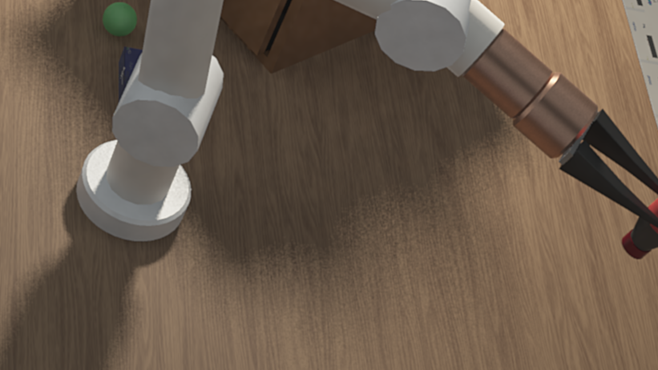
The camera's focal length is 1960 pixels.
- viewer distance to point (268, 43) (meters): 2.3
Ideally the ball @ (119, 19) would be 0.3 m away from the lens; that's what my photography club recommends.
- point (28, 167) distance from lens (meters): 2.1
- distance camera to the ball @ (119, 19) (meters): 2.3
